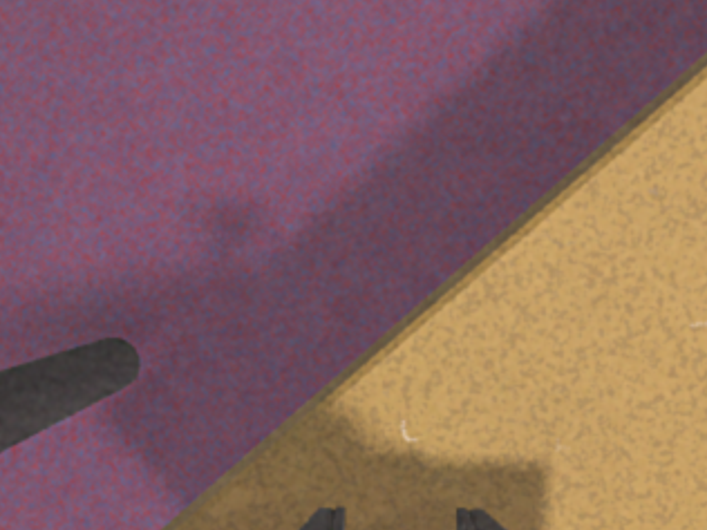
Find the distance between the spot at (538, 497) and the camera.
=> 15.8 centimetres.
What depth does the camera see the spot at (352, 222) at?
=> 104.7 centimetres.
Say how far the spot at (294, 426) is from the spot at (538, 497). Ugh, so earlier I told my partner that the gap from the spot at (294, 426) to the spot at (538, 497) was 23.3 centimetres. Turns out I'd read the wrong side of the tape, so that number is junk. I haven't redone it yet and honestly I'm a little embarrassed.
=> 6.7 centimetres.
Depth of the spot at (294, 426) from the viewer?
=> 16.2 centimetres.
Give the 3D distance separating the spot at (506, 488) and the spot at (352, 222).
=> 89.9 centimetres.
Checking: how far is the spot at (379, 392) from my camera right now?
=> 15.9 centimetres.
